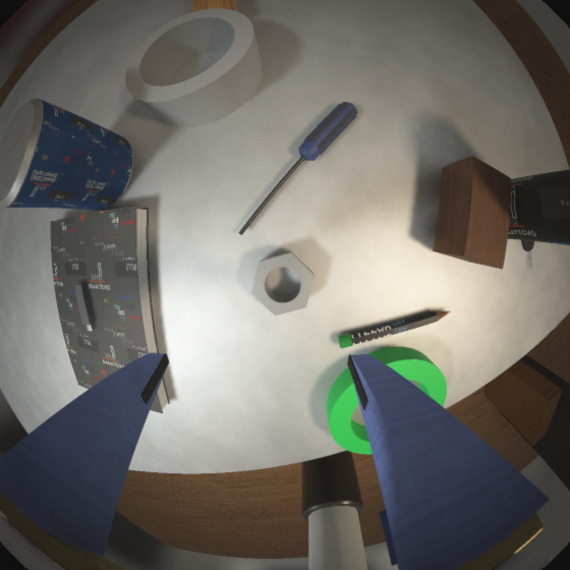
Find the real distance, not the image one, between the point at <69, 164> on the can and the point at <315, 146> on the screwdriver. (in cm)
16.7 centimeters

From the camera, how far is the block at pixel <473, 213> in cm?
12 centimeters

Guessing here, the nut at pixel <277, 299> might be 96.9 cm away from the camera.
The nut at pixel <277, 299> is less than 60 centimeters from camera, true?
yep

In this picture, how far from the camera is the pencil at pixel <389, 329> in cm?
17.3 centimeters

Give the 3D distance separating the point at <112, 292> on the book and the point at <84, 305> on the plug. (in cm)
3.8 centimeters

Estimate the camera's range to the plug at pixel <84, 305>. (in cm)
16.6 centimeters

